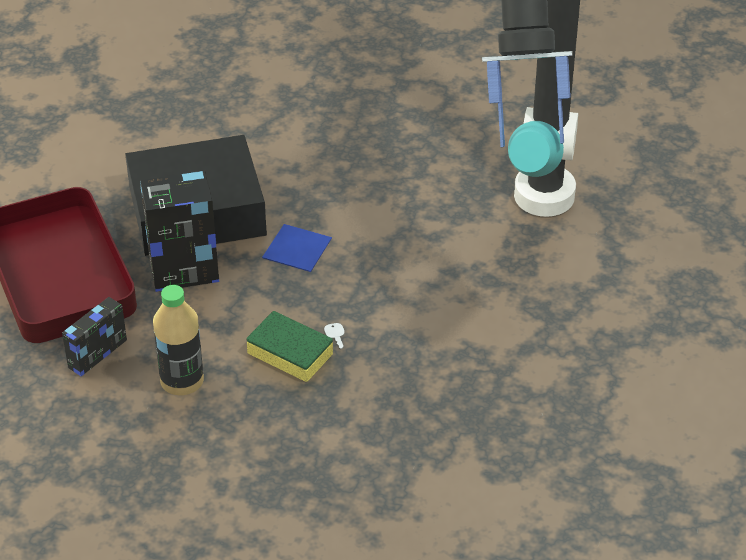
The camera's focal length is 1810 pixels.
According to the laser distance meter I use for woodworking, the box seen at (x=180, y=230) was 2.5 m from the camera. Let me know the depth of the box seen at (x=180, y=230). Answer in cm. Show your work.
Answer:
Depth ≈ 250.0 cm (given)
No estimate is needed, so the answer is 250.0 cm.
